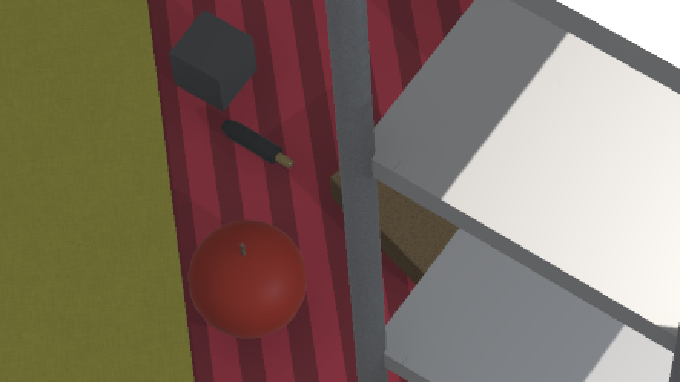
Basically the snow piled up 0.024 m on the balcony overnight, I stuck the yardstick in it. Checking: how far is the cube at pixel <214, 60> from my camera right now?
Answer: 1.5 m.
